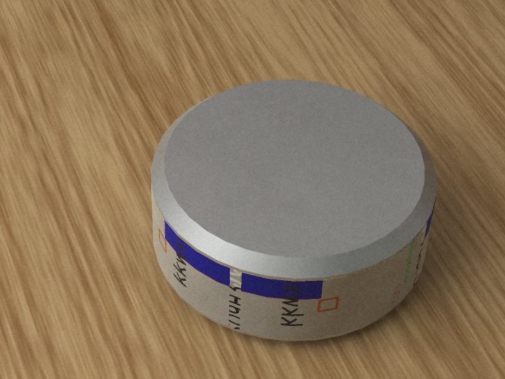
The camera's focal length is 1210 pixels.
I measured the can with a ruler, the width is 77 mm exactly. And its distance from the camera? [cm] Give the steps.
True span = 7.7 cm (from the question)
Edge pixels: (152, 210), (433, 210)
Span in the image = 433 − 152 = 281 px
Depth = focal length × true span ÷ span in the image = 1210 × 7.7 ÷ 281 = 33.2 cm
